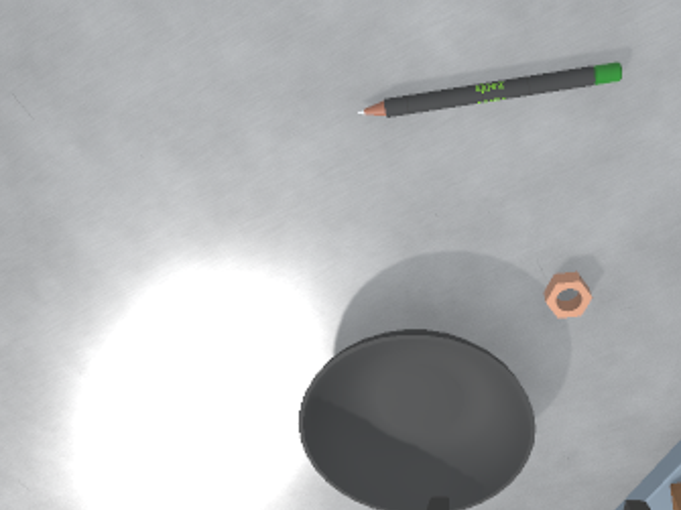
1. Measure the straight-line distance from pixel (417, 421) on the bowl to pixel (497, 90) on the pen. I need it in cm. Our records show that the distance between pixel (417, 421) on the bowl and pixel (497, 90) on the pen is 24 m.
I think there's been a mix-up: it looks like 24.3cm, not 24 m.
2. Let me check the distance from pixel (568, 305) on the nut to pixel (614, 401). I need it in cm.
9.4cm
